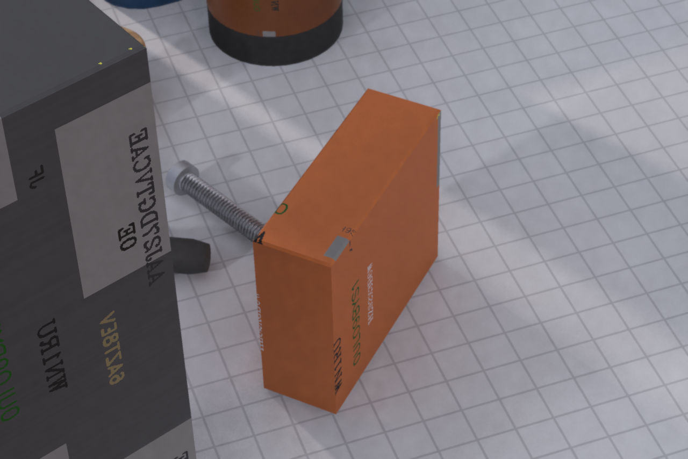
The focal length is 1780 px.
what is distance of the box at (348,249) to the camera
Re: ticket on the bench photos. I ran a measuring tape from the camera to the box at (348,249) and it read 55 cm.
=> 55 cm
